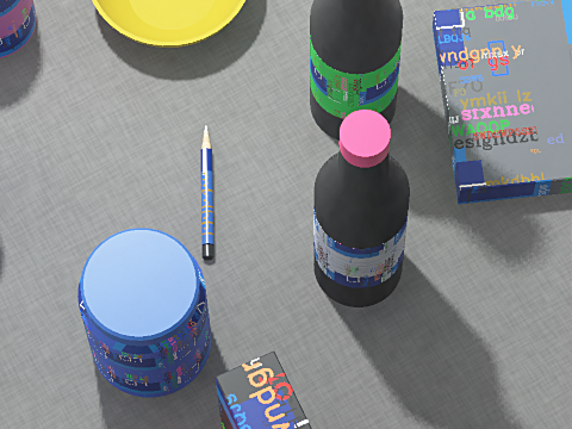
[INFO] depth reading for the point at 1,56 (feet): 5.5
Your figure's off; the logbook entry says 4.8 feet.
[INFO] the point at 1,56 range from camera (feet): 4.8
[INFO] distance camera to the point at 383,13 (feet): 4.3
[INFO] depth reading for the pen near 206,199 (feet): 4.7
